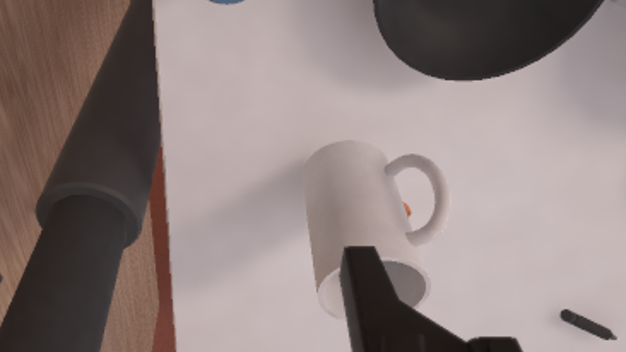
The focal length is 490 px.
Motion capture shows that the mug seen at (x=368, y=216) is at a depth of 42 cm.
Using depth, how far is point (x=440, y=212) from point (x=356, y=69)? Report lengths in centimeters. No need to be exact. About 14 cm
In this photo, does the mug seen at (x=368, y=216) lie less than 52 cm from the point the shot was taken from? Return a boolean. True
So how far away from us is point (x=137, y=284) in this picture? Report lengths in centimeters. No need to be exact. About 182 cm
